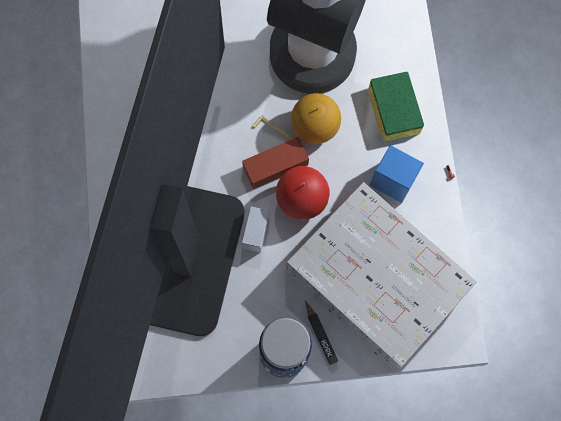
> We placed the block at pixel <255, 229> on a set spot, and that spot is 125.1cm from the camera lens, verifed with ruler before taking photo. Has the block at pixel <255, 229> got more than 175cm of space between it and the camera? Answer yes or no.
no
